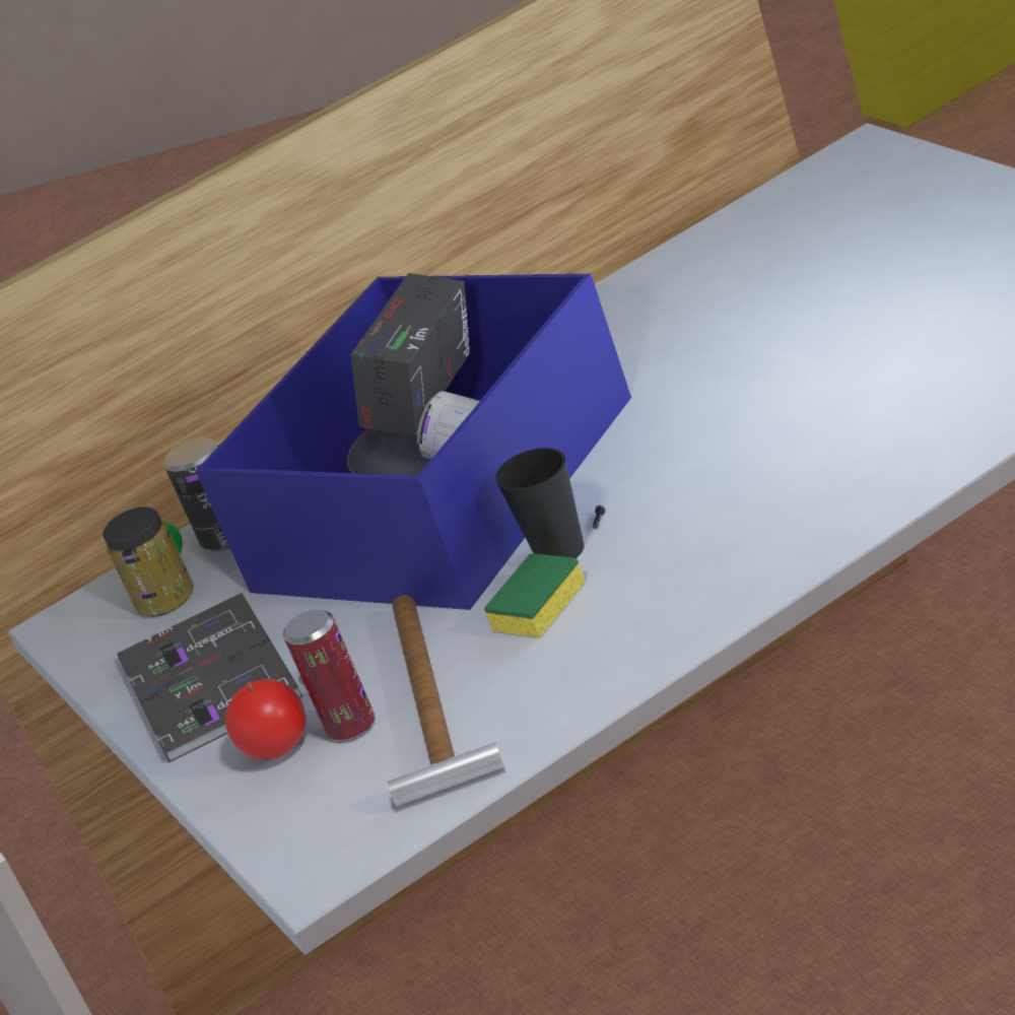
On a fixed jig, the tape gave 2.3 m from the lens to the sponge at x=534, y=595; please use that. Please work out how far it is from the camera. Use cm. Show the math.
Depth = 230.0 cm (your figure)
No estimate is needed, so the answer is 230.0 cm.
